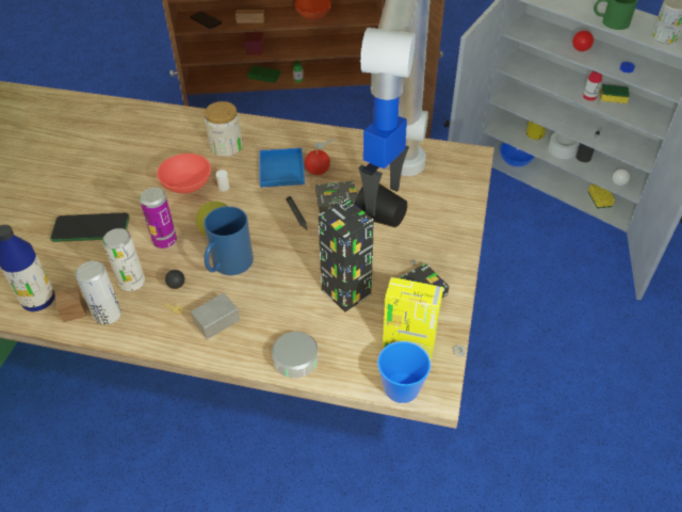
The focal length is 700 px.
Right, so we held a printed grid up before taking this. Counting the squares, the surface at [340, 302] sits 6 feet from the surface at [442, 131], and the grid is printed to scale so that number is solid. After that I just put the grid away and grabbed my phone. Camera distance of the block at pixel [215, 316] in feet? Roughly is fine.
5 feet.
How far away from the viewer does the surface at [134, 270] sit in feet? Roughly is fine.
Depth: 5 feet.
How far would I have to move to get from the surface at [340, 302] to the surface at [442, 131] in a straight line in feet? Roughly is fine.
Straight line: 6 feet.
